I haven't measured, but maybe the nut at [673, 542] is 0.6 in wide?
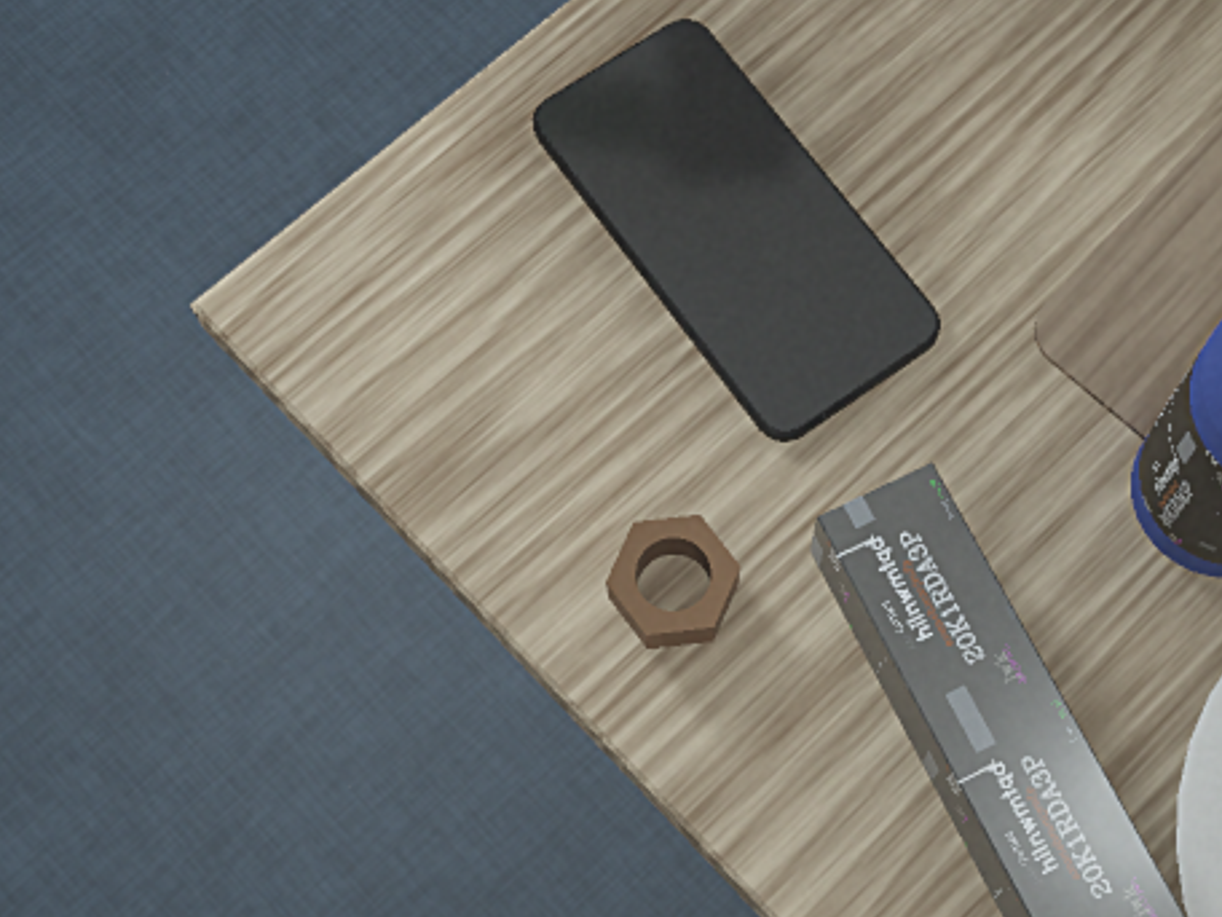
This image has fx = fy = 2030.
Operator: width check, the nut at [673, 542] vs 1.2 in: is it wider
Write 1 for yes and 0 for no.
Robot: 1
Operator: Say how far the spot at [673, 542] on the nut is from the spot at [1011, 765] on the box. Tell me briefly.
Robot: Just about 5.3 in.
